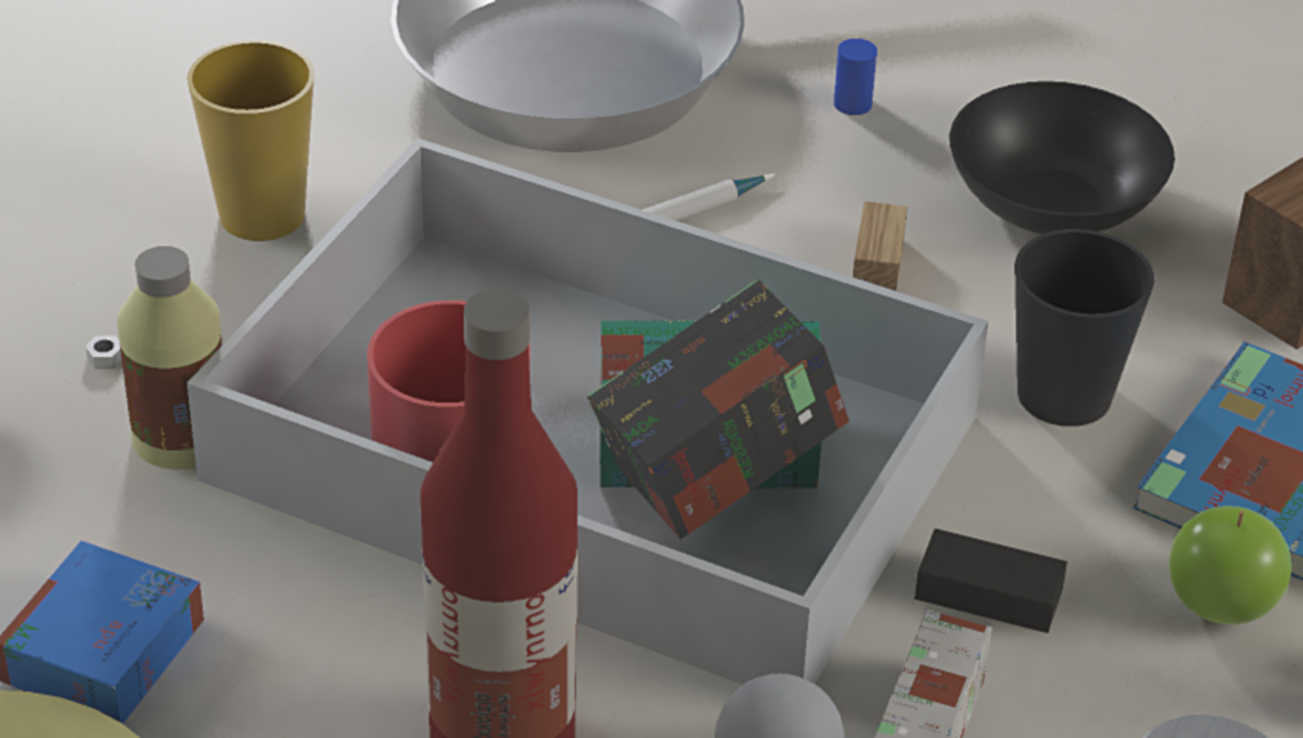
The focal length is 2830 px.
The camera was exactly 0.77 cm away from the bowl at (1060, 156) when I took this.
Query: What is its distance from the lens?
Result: 0.77 cm can't be right. It looks like about 188 cm.
